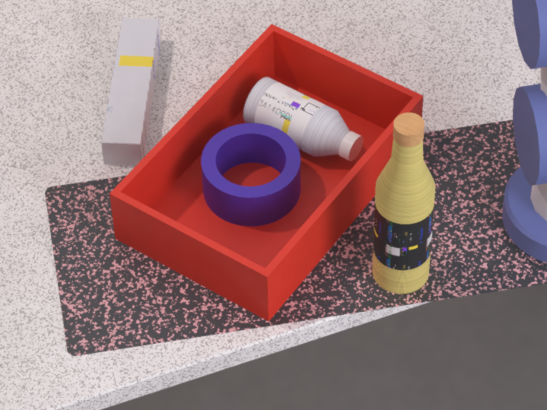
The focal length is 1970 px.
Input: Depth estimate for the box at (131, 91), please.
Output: 2.2 meters
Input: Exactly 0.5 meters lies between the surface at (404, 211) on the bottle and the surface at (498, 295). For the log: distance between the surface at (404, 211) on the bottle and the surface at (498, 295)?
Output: 0.5 meters
